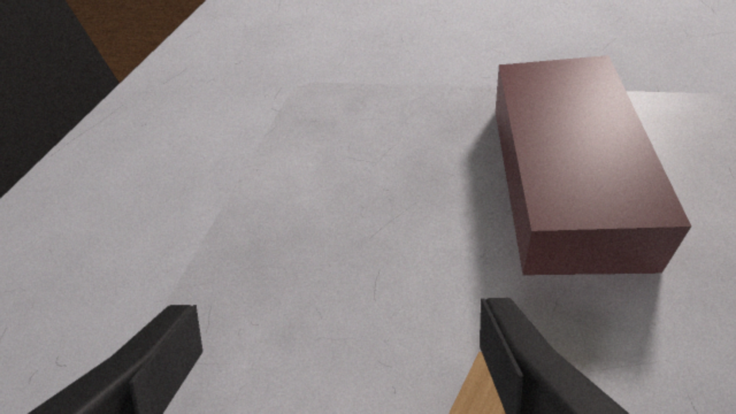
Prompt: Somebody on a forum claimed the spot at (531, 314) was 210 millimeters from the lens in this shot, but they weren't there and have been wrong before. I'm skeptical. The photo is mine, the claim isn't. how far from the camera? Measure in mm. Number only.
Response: 164

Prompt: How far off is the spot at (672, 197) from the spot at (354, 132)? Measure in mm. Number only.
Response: 147

